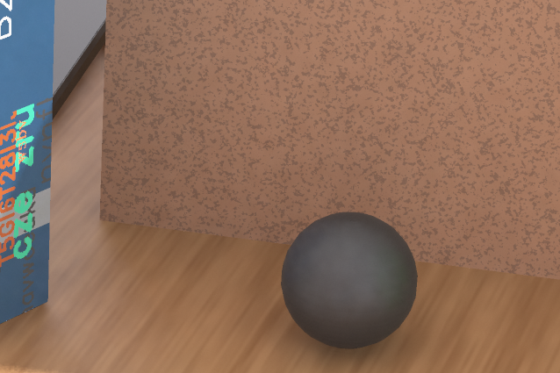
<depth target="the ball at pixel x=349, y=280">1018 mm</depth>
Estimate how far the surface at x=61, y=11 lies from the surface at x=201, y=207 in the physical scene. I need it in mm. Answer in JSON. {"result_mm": 194}
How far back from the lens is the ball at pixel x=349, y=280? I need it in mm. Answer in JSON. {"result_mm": 1018}
